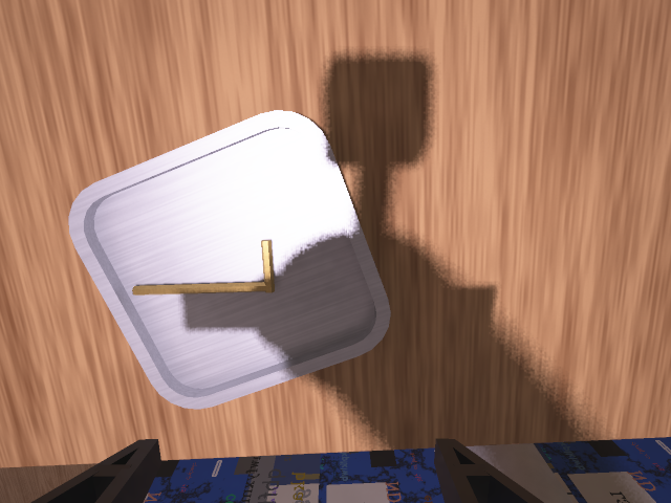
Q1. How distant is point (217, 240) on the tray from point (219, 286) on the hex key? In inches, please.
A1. Around 0.9in, point to point.

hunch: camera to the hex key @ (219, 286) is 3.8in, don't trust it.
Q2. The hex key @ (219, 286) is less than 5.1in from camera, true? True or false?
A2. false

